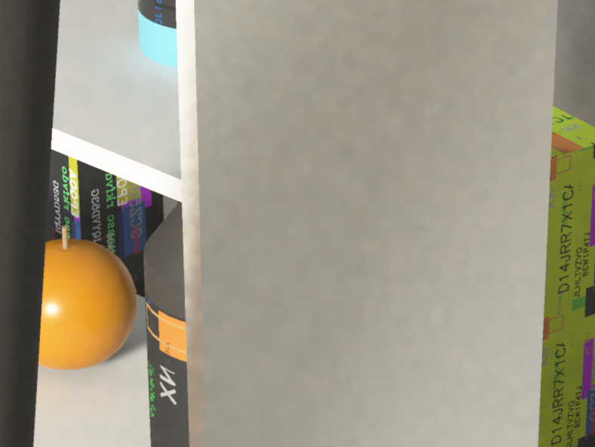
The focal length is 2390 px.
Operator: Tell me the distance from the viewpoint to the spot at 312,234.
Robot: About 816 millimeters
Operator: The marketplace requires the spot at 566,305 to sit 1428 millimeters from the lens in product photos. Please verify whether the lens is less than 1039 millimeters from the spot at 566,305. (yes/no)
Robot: No
